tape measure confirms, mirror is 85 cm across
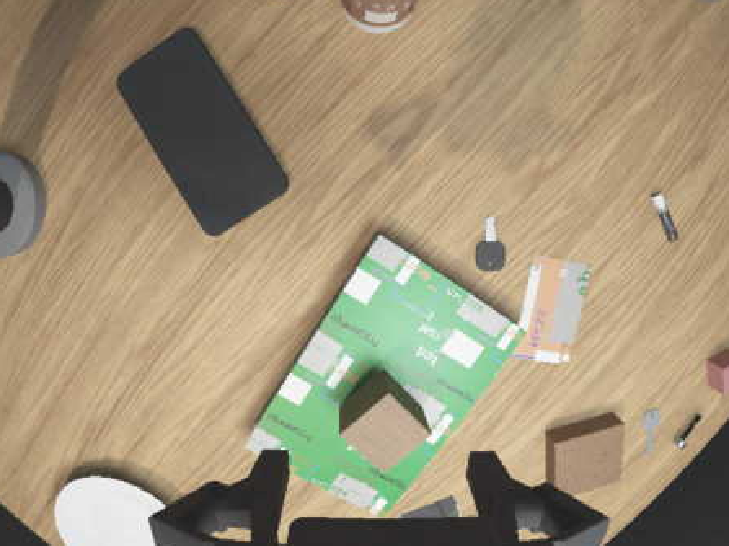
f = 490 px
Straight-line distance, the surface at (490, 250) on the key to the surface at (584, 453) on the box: 20 cm.
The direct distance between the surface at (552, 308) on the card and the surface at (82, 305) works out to 38.8 cm.
